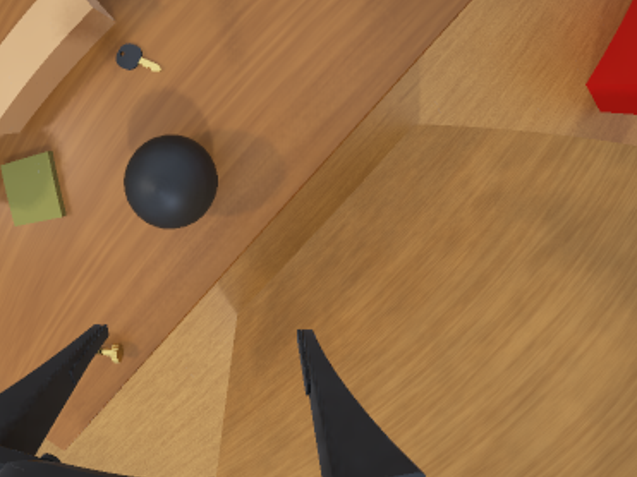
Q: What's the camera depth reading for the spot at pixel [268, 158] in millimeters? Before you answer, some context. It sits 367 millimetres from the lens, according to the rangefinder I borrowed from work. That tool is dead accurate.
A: 367 millimetres
